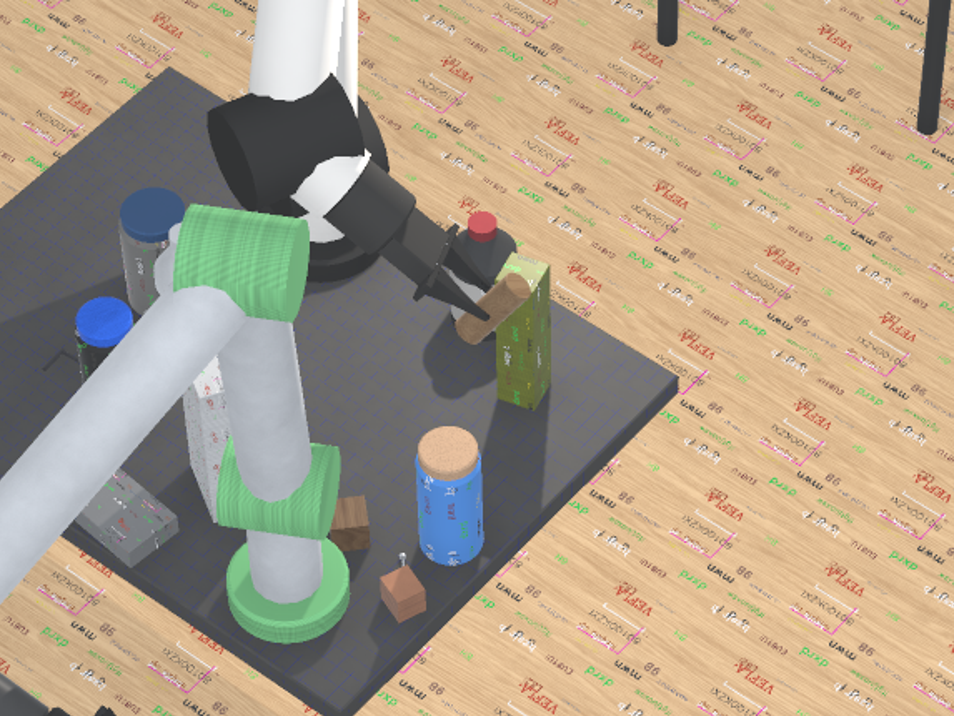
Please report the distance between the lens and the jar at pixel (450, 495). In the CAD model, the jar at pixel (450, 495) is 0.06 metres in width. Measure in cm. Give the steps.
Physical size = 6.0 cm (from the question)
Edges: (418, 496), (481, 496)
Apparent size = 481 - 418 = 63 px
Focal length ≈ 3870 px
Depth = focal length × physical size / apparent size = 3870 × 6.0 / 63 = 368.6 cm
